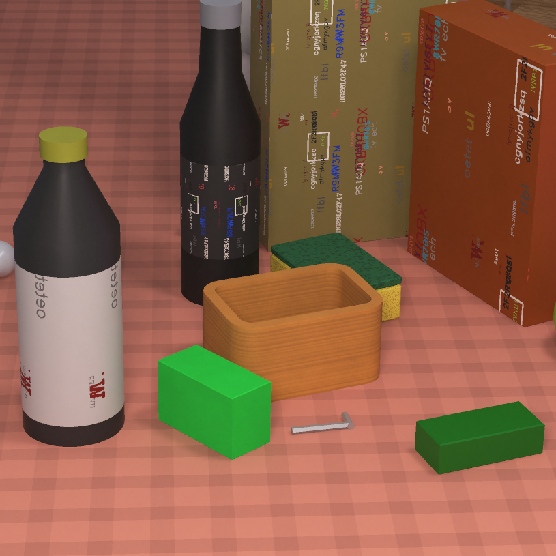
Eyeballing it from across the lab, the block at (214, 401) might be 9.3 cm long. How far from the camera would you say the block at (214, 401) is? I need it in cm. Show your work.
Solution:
True size ≈ 8.4 cm
Opposite edges: (157, 374), (269, 430)
Size in the image = √((269 − 157)² + (430 − 374)²) = 125 px
Focal length ≈ 1800 px
Distance from the camera = focal length × true size ÷ size in the image = 1800 × 8.4 ÷ 125 = 121.0 cm
